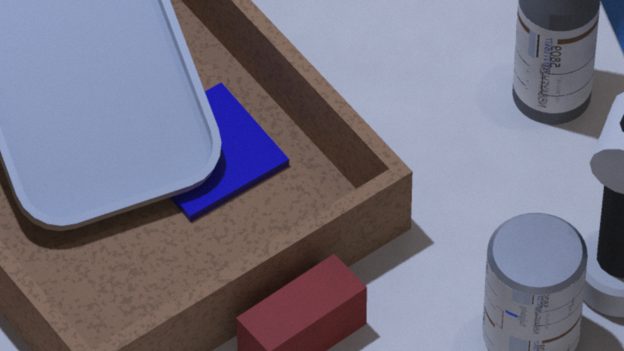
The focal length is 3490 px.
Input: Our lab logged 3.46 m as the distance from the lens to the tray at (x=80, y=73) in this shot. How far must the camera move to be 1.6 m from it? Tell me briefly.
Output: That would be 1.86 m.
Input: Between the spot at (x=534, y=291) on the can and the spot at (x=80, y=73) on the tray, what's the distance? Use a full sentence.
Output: The segment joining the spot at (x=534, y=291) on the can and the spot at (x=80, y=73) on the tray has a length of 0.54 m.
